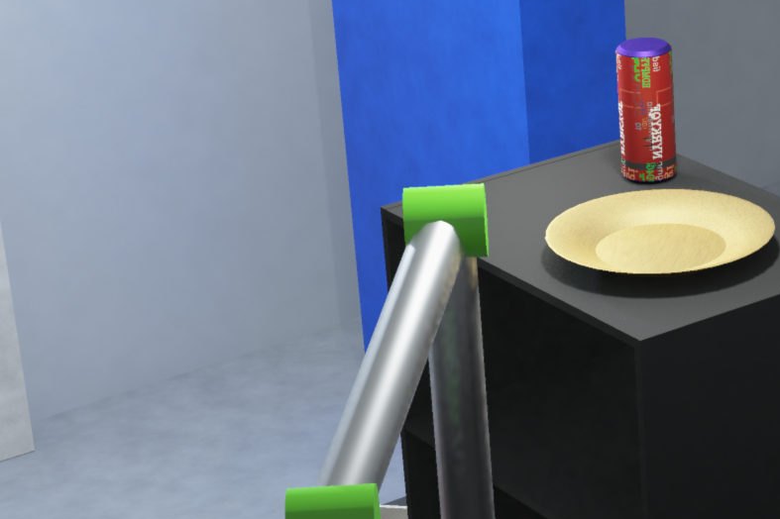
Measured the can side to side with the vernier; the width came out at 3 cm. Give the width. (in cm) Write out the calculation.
Actual size = 3.0 cm (given)
Answer: 3.0 cm
